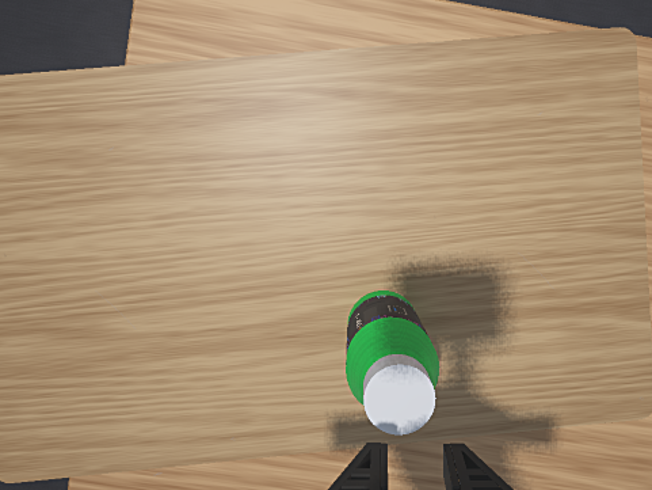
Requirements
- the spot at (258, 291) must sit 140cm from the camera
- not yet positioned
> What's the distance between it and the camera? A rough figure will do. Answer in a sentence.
The camera depth at the spot at (258, 291) is 32cm.
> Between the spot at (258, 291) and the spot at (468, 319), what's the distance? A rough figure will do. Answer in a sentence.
The spot at (258, 291) and the spot at (468, 319) are 14cm apart.
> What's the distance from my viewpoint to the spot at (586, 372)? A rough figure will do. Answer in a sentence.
The distance from the camera to the spot at (586, 372) is 31cm.
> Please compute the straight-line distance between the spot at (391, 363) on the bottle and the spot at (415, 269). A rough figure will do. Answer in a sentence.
Measured point to point, the spot at (391, 363) on the bottle and the spot at (415, 269) are 11cm apart.
